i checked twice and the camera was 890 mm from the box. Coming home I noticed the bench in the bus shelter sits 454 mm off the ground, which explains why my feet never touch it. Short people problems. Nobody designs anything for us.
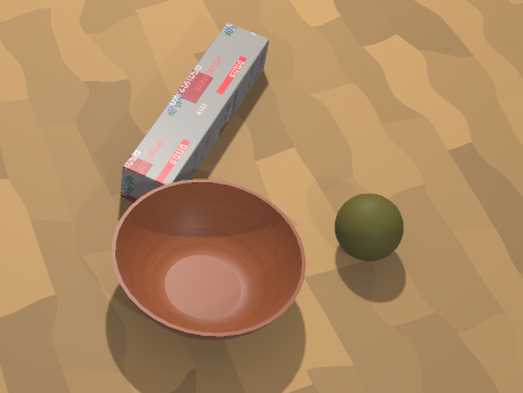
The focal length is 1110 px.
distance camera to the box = 890 mm
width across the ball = 49 mm
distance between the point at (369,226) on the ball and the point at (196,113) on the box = 169 mm
